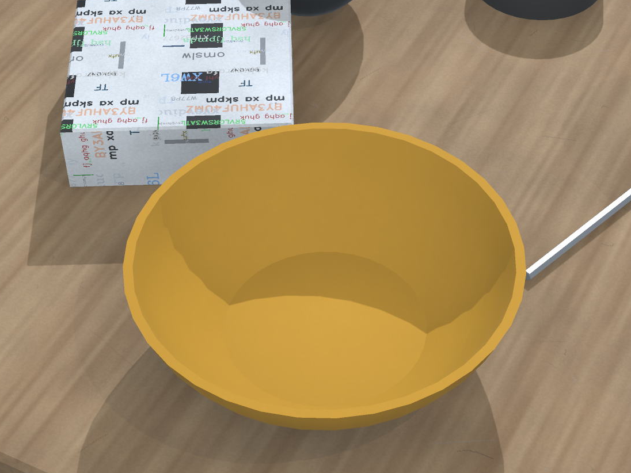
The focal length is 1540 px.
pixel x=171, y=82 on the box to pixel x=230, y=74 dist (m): 0.021
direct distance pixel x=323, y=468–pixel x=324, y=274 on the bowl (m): 0.075
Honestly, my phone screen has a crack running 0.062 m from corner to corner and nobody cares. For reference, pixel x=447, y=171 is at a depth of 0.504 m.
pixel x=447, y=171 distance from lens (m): 0.504
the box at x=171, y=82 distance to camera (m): 0.545
